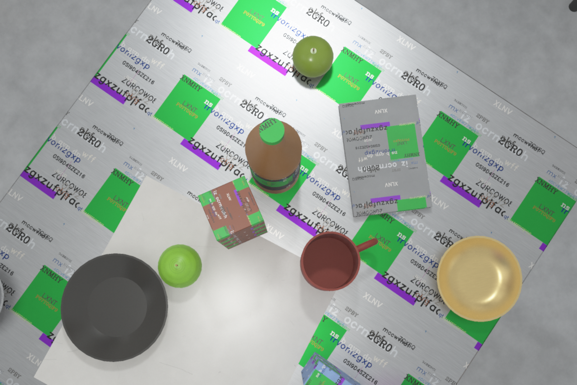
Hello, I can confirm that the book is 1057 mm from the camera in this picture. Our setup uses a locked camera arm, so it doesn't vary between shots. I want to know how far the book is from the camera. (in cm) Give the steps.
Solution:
Distance from the camera = 105.7 cm, as given
Answer: 105.7 cm
